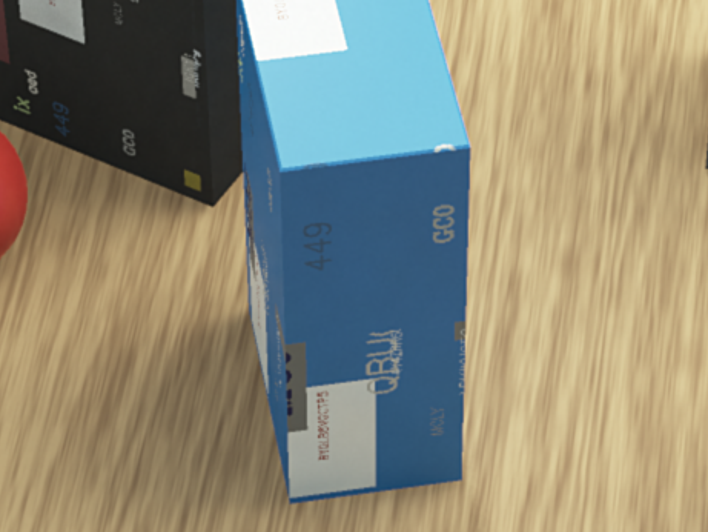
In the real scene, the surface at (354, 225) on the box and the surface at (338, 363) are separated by 0.064 m, point to point.
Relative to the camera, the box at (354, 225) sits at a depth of 1.087 m.
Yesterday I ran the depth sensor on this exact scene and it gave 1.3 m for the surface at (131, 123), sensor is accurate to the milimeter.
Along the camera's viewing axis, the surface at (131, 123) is 1.3 m out.
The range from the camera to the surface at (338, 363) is 1.159 m.
